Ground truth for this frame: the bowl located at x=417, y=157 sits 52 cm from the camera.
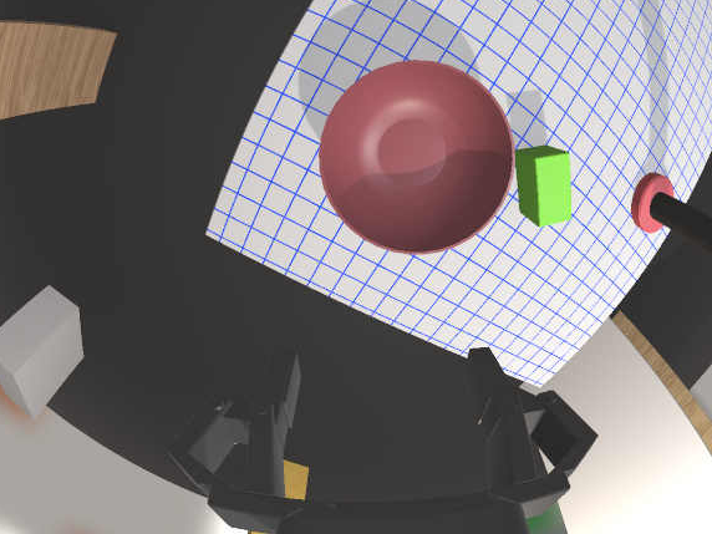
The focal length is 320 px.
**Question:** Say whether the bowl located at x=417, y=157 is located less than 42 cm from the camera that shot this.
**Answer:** Nope

